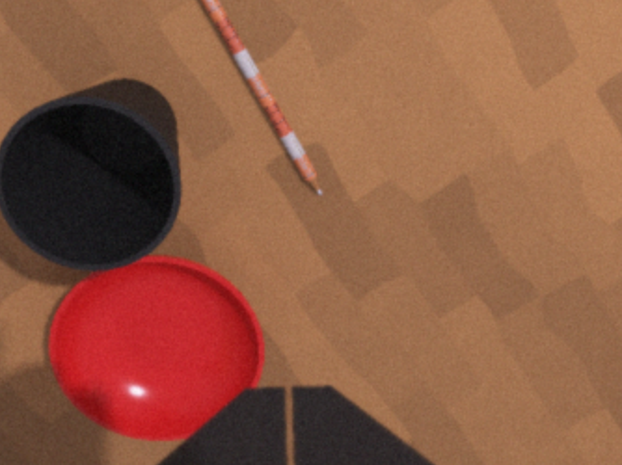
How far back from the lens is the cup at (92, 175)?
362mm.
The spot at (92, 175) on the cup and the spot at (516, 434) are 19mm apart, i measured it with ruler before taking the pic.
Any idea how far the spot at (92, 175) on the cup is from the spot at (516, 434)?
It looks closer to 314mm, so I'd double-check that 19mm.
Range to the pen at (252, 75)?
362mm.
